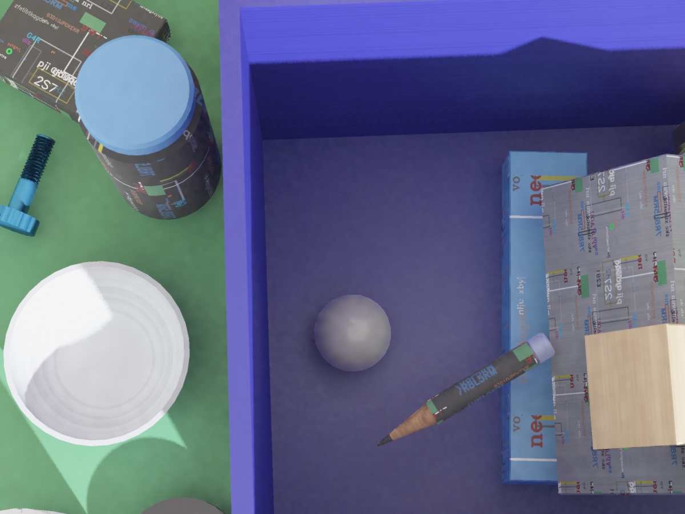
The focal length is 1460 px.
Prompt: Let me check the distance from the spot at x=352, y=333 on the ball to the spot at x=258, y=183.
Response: 9.7 centimetres

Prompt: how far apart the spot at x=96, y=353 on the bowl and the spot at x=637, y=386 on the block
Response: 33 centimetres

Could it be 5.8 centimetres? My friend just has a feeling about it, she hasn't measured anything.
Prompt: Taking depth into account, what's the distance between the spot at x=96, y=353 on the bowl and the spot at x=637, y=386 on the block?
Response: 33 centimetres

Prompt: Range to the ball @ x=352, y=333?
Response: 79.4 centimetres

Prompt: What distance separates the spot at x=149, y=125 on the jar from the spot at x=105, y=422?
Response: 19.7 centimetres

